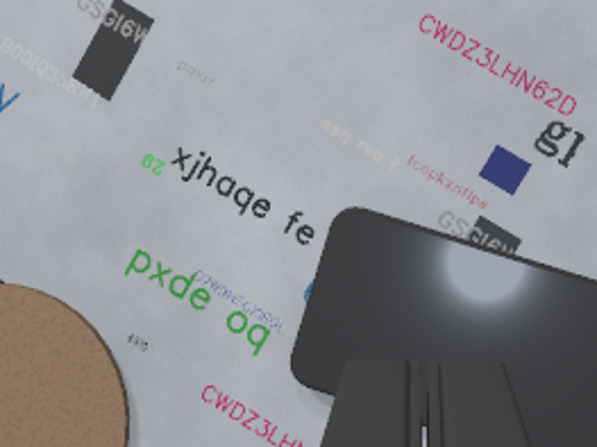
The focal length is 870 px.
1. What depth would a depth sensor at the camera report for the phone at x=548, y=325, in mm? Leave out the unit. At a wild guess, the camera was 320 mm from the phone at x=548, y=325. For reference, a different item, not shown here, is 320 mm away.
296
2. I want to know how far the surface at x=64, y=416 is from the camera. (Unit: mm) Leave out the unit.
338
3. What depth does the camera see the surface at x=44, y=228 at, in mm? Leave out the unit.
345
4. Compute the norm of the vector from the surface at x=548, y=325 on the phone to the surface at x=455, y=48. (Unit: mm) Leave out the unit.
105
